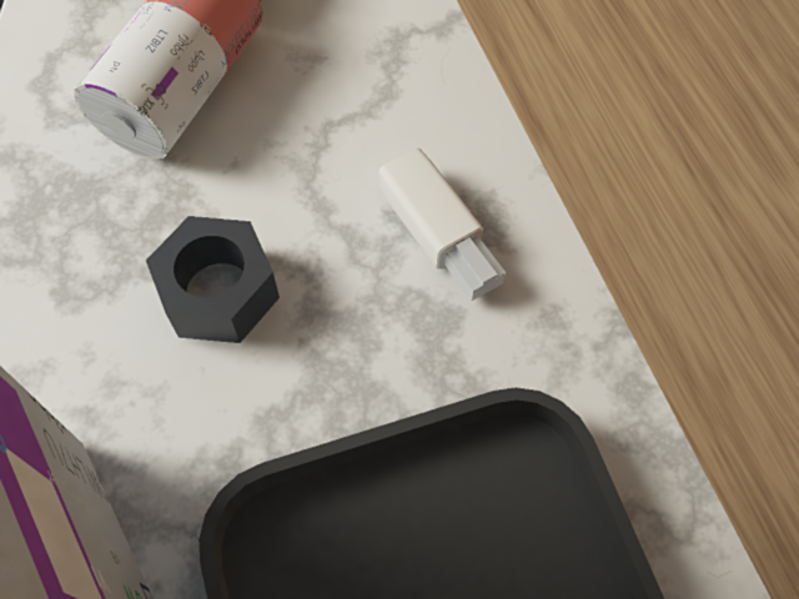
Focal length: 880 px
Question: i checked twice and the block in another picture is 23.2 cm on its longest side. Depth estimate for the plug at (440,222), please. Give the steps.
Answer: Actual size ≈ 1.8 cm
Endpoints: (418, 242), (466, 207)
Size in the image = √((466 - 418)² + (242 - 207)²) = 59 px
Depth = focal length × actual size / size in the image = 880 × 1.8 / 59 = 26.8 cm
